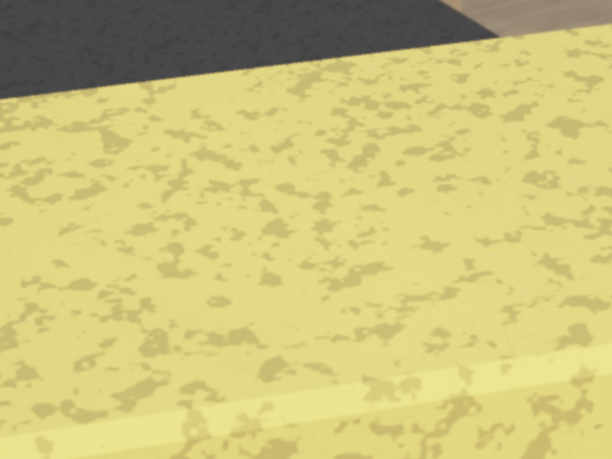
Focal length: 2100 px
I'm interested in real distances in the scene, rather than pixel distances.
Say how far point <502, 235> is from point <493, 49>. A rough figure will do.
2 inches
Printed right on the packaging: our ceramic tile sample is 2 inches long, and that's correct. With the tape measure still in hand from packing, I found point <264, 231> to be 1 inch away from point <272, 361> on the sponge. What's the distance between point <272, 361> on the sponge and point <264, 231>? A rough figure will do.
1 inch
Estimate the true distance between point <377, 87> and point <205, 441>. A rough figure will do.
3 inches
